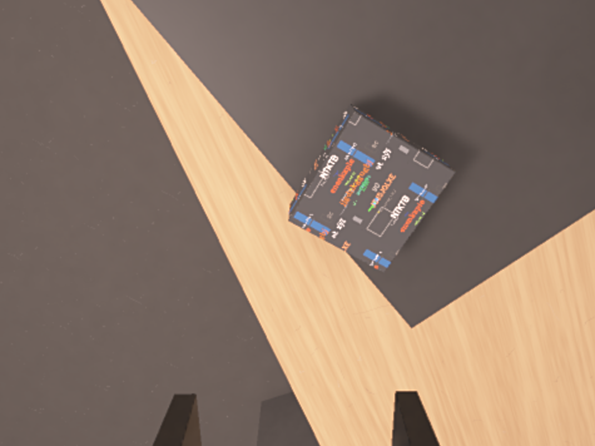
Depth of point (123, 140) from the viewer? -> 129.5 centimeters
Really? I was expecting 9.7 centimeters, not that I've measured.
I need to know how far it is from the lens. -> 129.5 centimeters
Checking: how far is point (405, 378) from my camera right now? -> 47.8 centimeters
